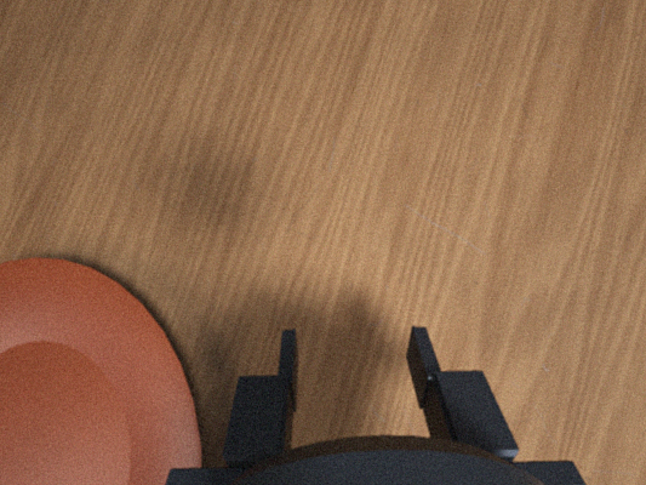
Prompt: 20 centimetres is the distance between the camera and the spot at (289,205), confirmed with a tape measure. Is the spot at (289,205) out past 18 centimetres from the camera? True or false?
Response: True

